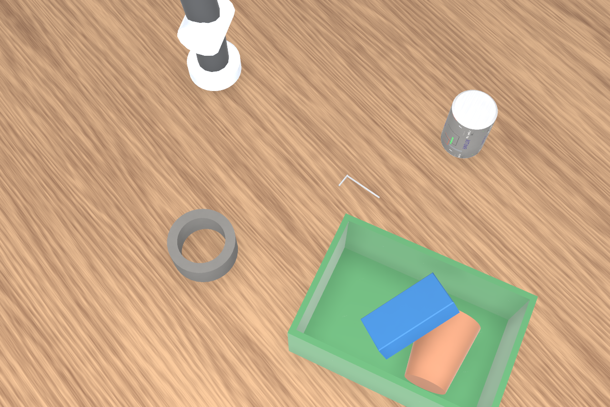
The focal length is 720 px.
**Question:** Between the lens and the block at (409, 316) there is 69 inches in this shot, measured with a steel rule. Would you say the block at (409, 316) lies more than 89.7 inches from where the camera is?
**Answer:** No

